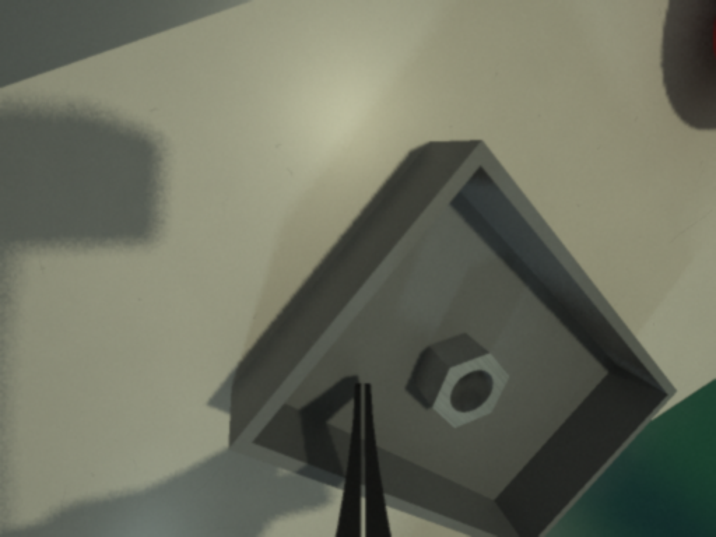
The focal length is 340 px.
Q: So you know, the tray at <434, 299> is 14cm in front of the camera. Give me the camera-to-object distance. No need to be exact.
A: 14cm.
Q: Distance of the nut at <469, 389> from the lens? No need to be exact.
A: Around 15cm.
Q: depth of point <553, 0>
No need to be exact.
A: Around 12cm.
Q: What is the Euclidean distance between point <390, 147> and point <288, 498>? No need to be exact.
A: Around 16cm.
